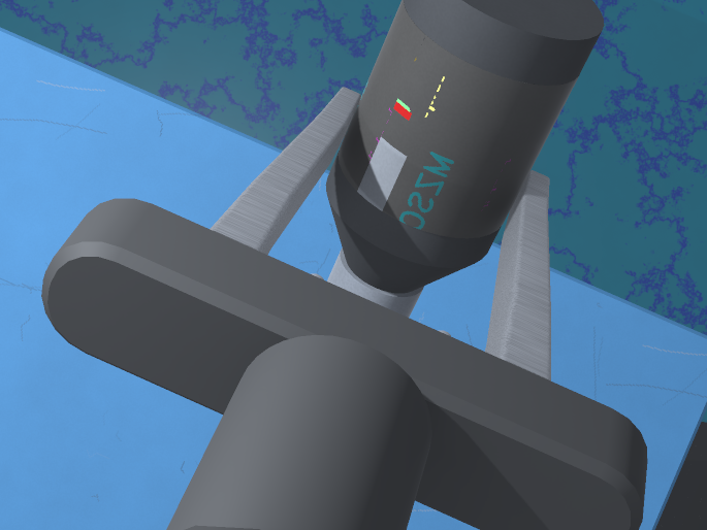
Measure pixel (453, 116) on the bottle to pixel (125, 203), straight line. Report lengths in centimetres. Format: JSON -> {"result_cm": 11.3}
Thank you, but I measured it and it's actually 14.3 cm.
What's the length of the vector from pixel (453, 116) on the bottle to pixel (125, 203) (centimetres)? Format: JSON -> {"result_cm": 14.3}
